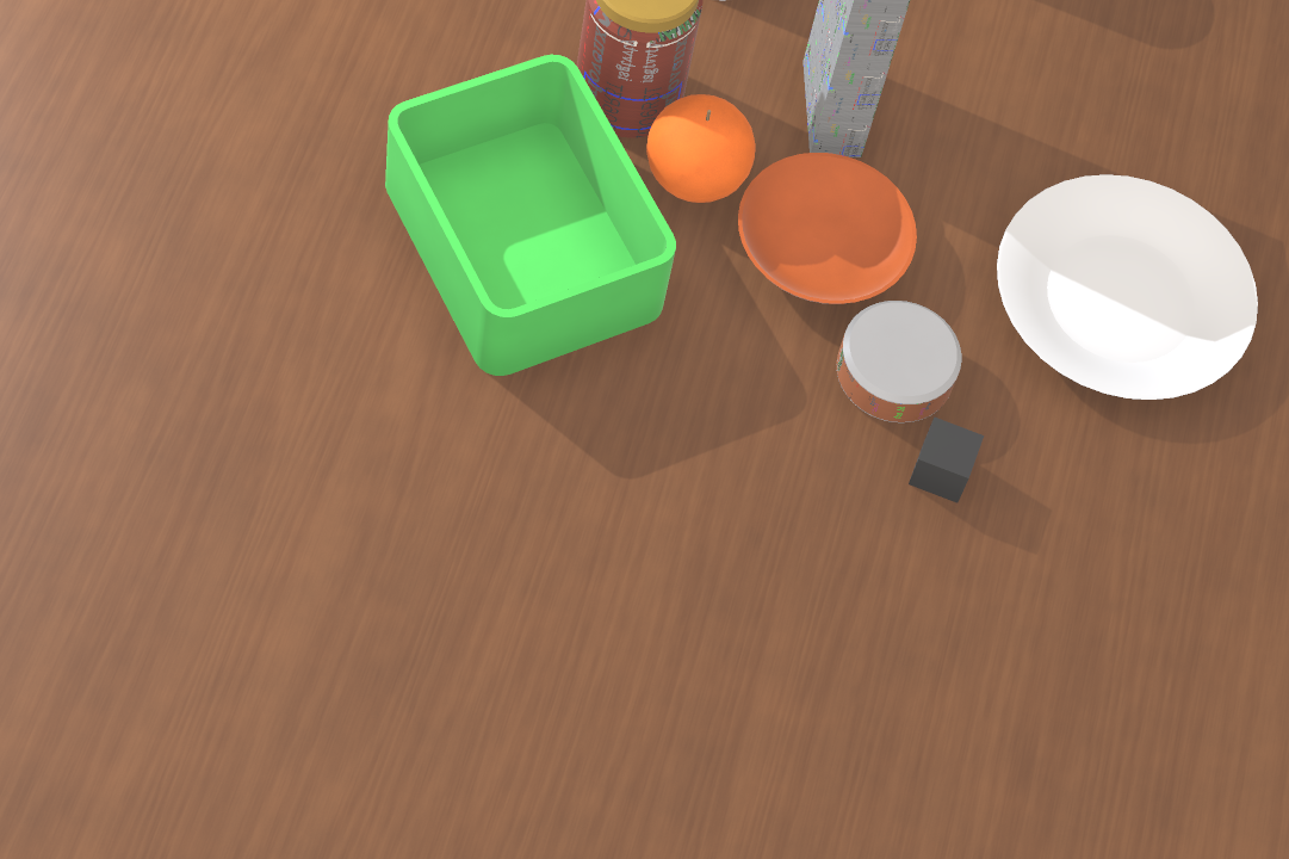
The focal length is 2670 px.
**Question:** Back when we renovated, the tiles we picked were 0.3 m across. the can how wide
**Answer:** roughly 0.08 m

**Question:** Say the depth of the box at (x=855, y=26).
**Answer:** roughly 1.87 m

